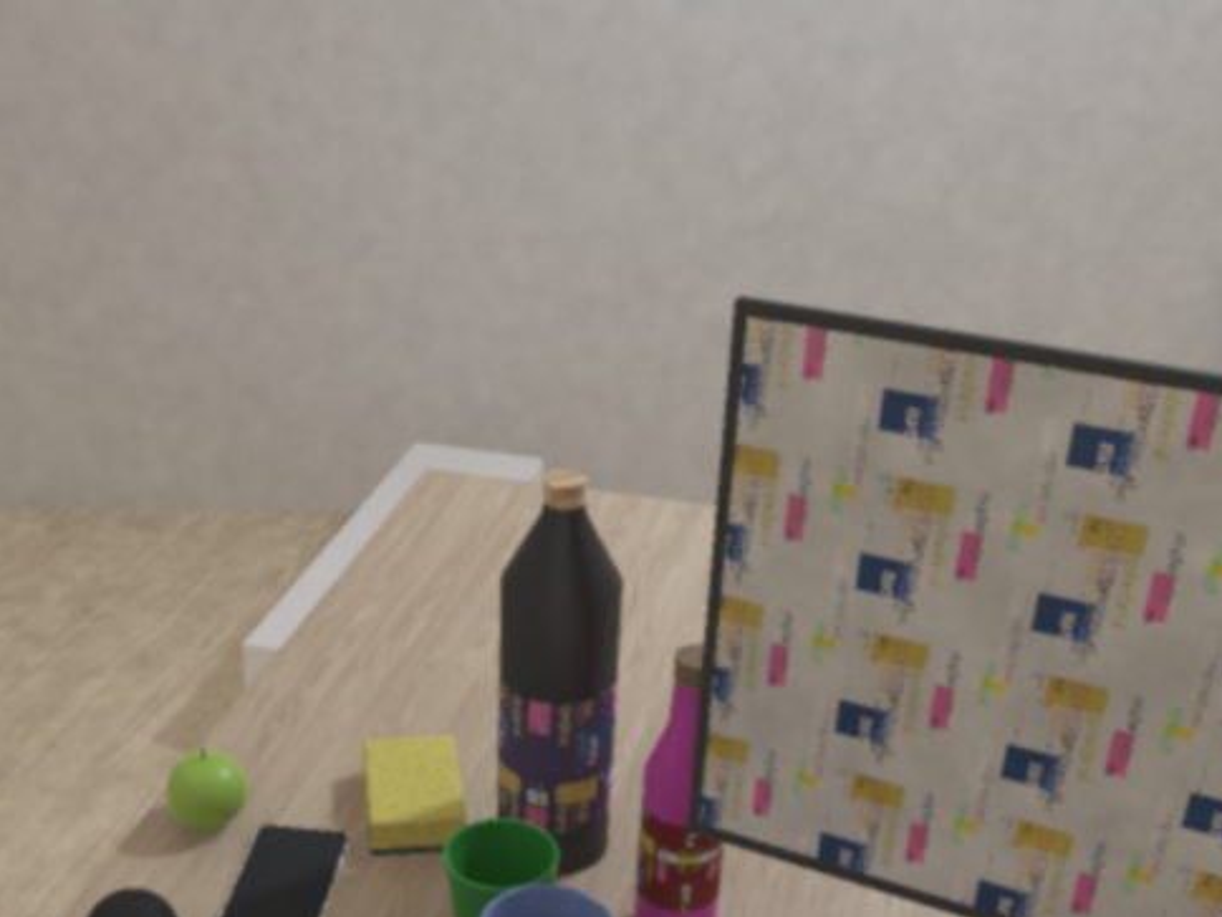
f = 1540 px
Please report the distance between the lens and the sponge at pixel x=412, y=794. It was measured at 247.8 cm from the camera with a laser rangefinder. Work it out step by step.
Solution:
Distance = 247.8 cm (your figure)
Answer: 247.8 cm
